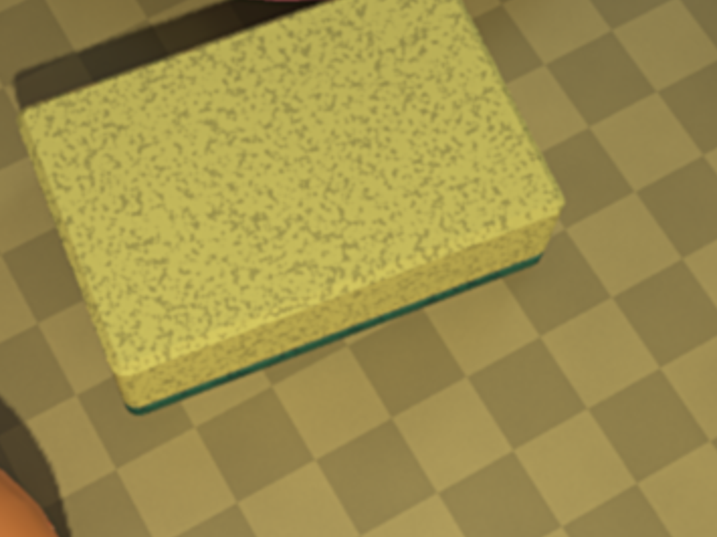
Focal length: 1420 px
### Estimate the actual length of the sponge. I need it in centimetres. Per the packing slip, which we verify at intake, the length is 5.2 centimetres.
It's 5.2 centimetres long.

